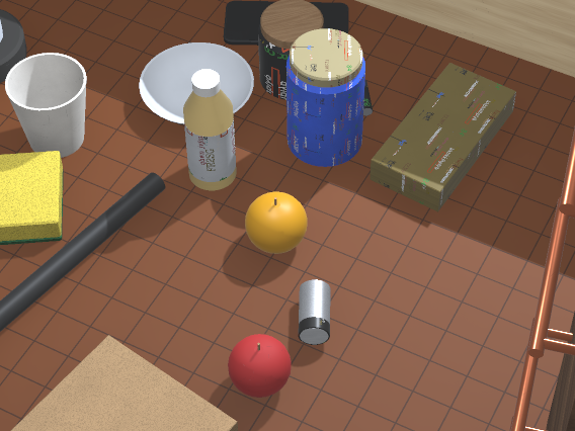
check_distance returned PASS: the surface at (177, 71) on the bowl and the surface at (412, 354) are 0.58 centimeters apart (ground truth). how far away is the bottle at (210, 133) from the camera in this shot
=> 156.2 centimeters
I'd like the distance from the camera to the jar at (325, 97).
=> 156.2 centimeters
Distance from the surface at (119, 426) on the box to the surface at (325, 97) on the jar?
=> 41.9 centimeters
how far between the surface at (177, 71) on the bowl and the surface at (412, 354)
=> It looks closer to 48.7 centimeters, so I'd double-check that 0.58 centimeters.
